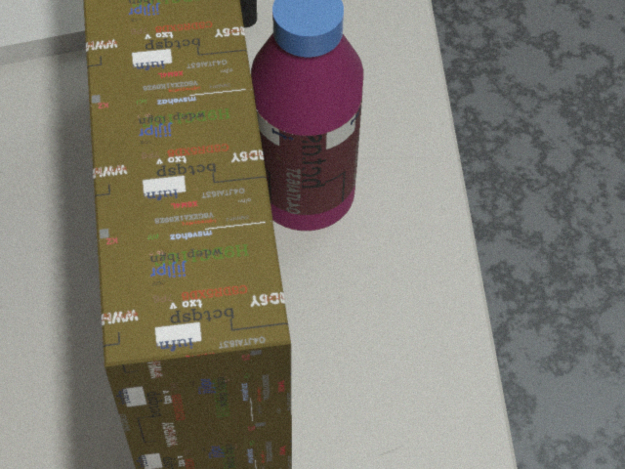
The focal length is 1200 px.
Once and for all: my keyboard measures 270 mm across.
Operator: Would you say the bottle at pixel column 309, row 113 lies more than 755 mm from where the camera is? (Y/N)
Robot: N
